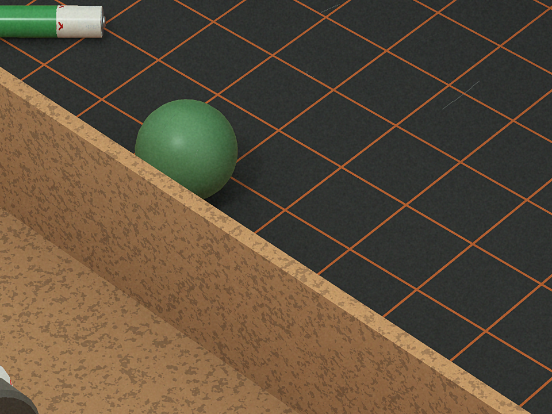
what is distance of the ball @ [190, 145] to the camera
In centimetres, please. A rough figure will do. ~117 centimetres
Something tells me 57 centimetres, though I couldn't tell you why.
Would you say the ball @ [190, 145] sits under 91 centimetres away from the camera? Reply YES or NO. NO
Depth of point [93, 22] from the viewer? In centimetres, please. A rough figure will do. ~127 centimetres
